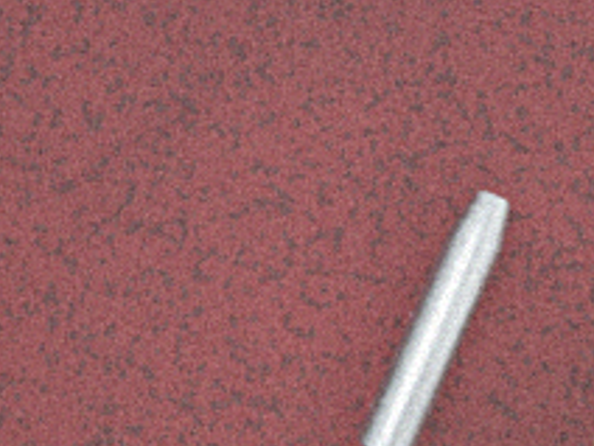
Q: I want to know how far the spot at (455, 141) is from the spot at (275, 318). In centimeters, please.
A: 4 cm
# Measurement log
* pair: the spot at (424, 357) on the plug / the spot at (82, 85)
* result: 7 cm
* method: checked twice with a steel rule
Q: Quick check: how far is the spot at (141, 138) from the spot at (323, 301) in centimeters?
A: 3.9 cm
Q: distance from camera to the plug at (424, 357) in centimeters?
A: 13.8 cm
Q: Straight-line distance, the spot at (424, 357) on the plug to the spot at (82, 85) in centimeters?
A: 7 cm
